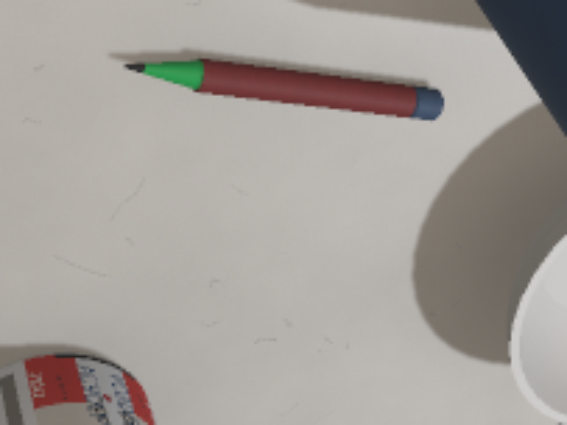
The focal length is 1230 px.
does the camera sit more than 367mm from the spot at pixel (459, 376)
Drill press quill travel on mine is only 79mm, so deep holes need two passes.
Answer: Yes
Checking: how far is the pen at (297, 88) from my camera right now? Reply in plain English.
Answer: The depth is 339mm.
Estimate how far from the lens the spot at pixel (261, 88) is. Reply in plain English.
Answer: 335mm or so.
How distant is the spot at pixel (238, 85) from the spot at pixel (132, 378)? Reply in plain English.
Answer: Around 106mm.
